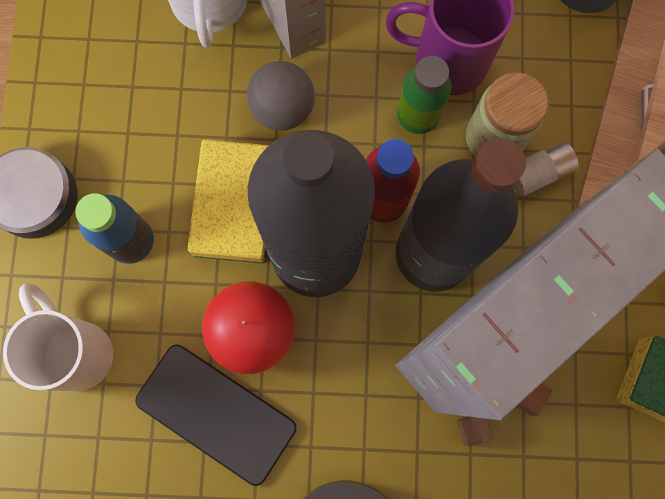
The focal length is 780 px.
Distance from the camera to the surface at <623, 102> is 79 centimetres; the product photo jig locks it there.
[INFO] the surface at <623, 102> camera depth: 79 centimetres
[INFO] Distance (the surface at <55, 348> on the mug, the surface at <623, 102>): 61.2 centimetres
